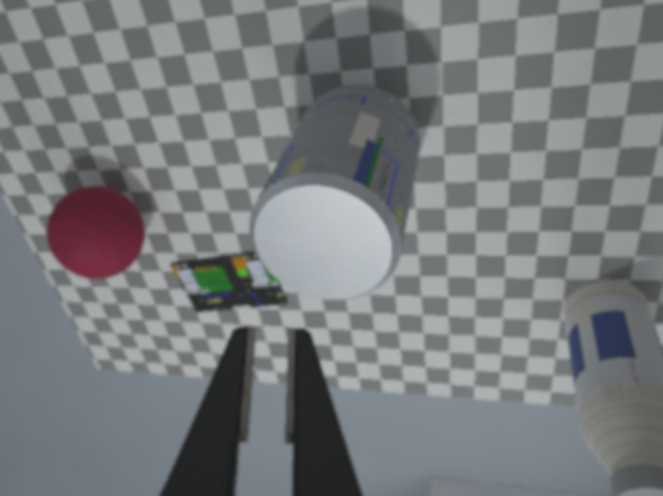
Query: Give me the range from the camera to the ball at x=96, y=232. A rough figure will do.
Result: It's 38 cm away.
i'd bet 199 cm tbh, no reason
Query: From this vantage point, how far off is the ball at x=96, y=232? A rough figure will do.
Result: About 38 cm.
